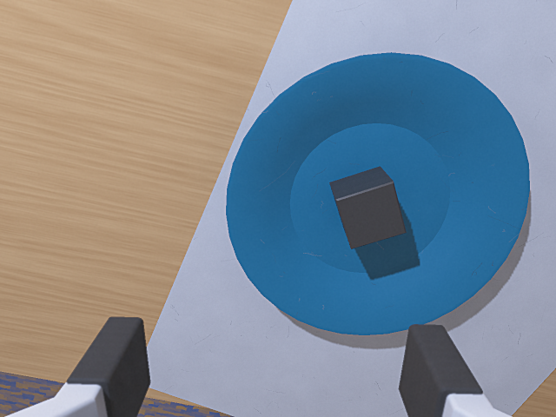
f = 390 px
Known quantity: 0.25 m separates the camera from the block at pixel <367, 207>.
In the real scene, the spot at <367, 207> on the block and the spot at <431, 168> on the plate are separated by 0.066 m, point to point.
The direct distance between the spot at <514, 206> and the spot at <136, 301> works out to 0.3 m.
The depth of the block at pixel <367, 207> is 0.25 m.
